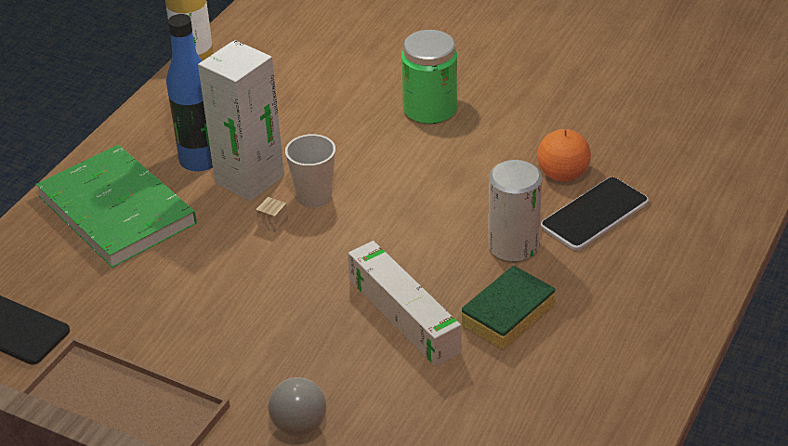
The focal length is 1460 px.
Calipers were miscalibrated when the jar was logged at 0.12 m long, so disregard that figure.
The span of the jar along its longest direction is 0.13 m.
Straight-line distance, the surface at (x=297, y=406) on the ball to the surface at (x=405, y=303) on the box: 0.21 m.
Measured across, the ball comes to 0.07 m.
